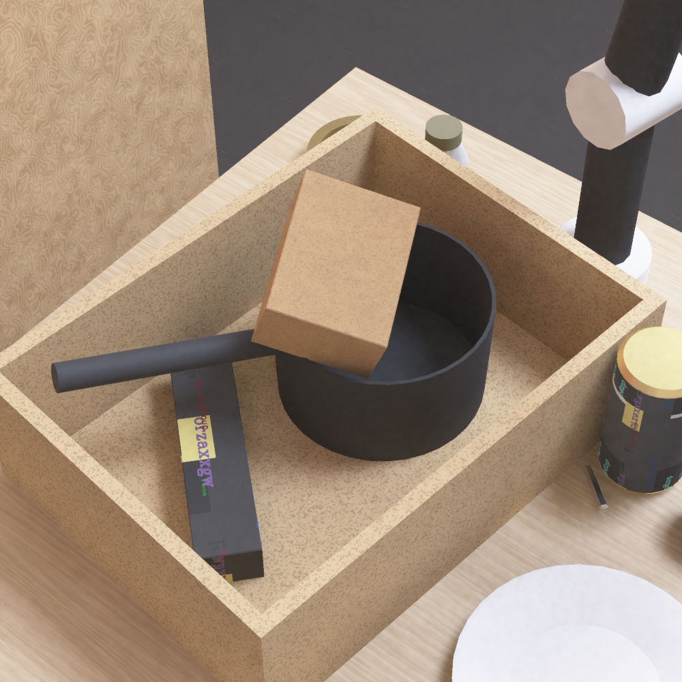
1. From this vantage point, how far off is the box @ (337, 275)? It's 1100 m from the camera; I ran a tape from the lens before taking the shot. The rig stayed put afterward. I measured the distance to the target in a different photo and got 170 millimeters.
About 1110 millimeters, going by the photo. Is 1100 m a typo?
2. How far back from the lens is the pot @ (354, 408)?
1145 millimeters
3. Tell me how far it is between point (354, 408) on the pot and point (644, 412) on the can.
208 millimeters
